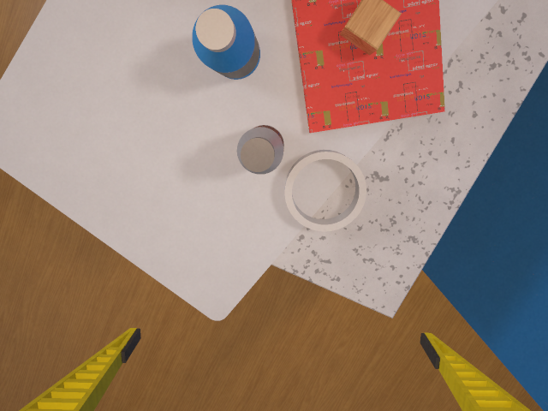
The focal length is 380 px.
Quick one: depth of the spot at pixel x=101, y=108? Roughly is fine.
44 centimeters
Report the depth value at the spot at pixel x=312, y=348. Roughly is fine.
127 centimeters
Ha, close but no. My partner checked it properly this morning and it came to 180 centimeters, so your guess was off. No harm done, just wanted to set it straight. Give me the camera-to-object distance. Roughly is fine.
180 centimeters
